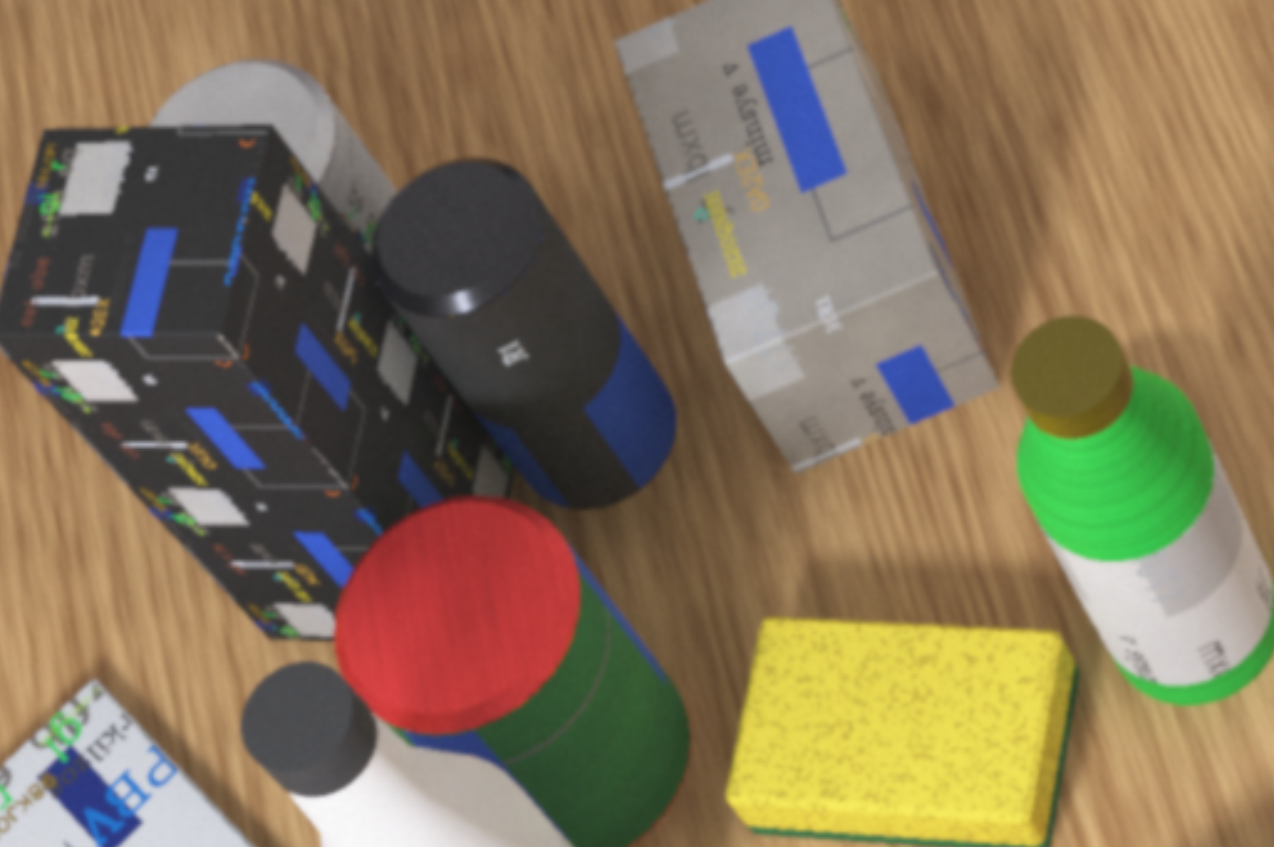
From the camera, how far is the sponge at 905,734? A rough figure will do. Roughly 1.2 meters
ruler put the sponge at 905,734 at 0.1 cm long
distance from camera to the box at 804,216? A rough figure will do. Roughly 1.3 meters
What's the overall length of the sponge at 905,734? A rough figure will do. It looks closer to 0.1 meters, so I'd double-check that 0.1 cm.
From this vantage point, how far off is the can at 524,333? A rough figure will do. Roughly 1.2 meters
